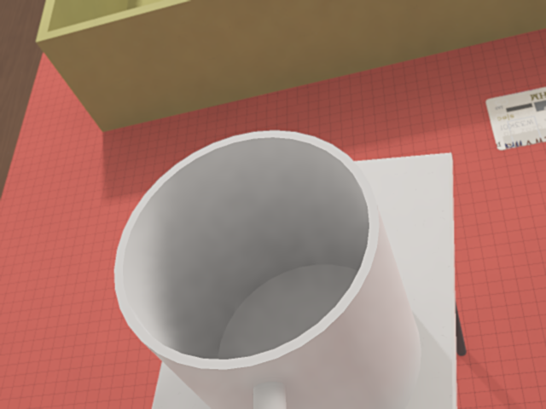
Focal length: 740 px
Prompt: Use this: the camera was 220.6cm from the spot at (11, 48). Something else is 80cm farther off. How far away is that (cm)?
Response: 300.6cm

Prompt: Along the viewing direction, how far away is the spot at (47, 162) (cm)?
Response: 71.9cm

